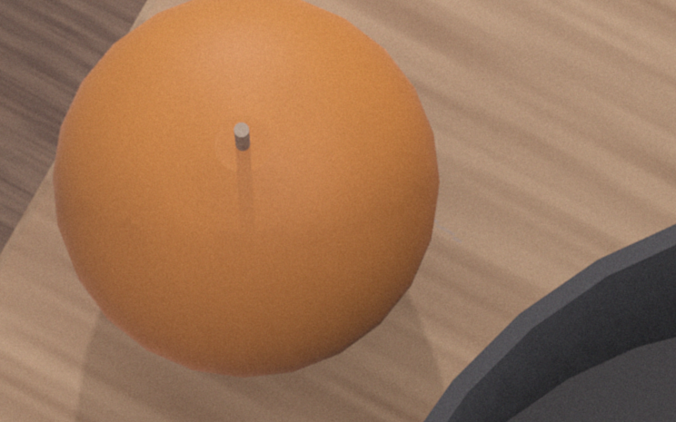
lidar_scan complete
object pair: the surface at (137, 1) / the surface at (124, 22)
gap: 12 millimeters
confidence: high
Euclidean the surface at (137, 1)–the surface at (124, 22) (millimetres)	12
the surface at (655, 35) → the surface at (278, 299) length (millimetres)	106
